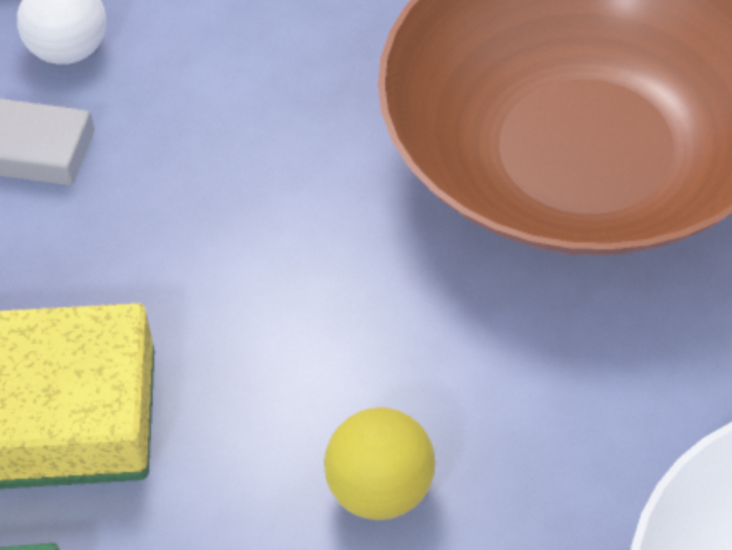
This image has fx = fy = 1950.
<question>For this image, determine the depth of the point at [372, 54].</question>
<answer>Approximately 91.3cm</answer>
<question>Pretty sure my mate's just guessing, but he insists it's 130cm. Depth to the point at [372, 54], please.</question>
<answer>Approximately 91.3cm</answer>
